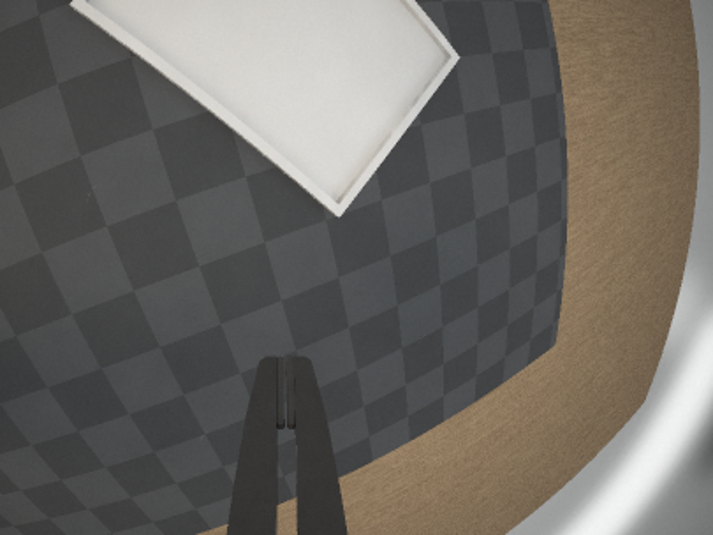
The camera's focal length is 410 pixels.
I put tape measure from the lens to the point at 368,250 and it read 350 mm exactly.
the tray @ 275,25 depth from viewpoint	247 mm
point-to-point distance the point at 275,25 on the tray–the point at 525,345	492 mm
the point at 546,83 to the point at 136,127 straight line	415 mm
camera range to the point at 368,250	350 mm
